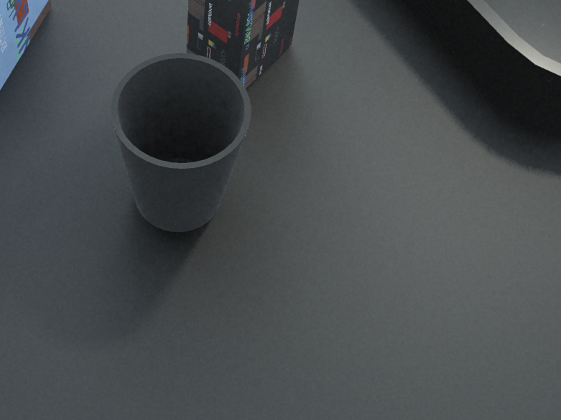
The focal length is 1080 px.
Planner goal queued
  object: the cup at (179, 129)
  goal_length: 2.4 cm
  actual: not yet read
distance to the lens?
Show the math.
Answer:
Actual size ≈ 8.9 cm
Edge pixels: (142, 215), (201, 56)
Size in the image = √((201 - 142)² + (215 - 56)²) = 170 px
Depth = focal length × actual size / size in the image = 1080 × 8.9 / 170 = 56.5 cm
